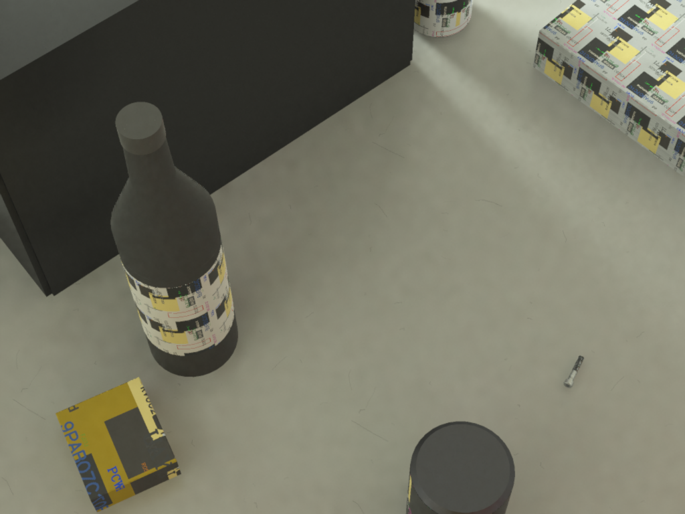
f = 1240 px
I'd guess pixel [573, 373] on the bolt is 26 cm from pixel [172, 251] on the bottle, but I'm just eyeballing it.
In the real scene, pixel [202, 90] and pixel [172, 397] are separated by 25.4 cm, point to point.
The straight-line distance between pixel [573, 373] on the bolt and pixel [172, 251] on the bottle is 36 cm.
